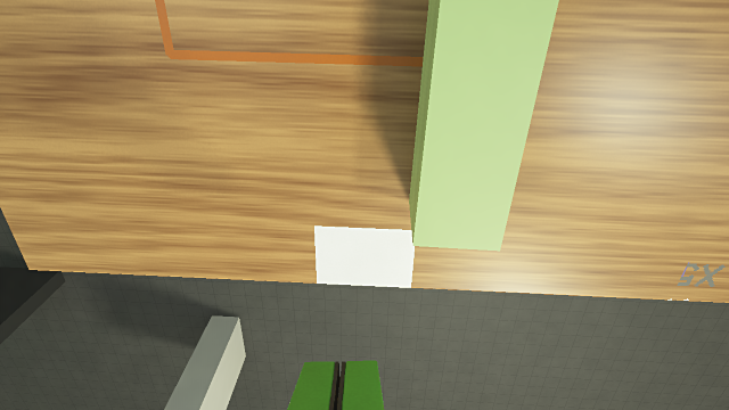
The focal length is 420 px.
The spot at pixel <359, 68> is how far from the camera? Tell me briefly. The distance between the lens and the spot at pixel <359, 68> is 16.7 cm.
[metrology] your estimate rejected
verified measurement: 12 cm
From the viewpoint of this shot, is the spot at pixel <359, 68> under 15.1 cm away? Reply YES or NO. YES
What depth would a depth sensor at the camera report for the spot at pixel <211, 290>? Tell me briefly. The spot at pixel <211, 290> sits 89.2 cm from the camera.
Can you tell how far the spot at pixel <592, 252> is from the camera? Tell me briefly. The z-distance from the camera to the spot at pixel <592, 252> is 14.6 cm.
